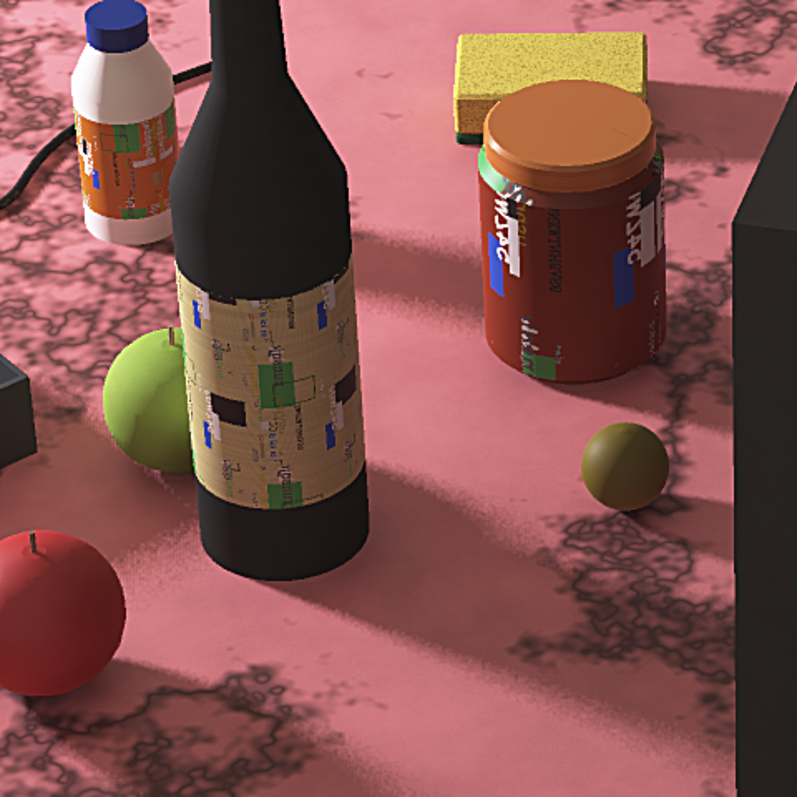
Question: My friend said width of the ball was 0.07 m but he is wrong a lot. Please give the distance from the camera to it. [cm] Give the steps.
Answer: Physical span ≈ 3.9 cm
Endpoints: (581, 465), (668, 465)
Span in pixels = 668 − 581 = 87 px
Focal length ≈ 4650 px
Distance = focal length × physical span ÷ span in pixels = 4650 × 3.9 ÷ 87 = 208.4 cm
